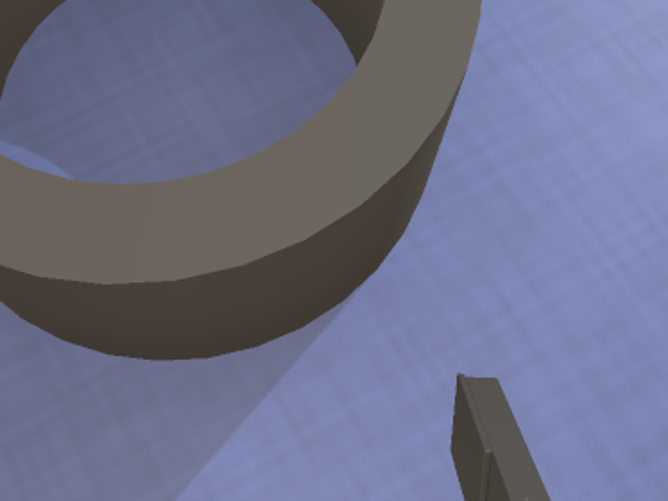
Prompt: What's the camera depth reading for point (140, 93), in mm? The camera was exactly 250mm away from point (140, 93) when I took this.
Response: The depth is 250 mm.

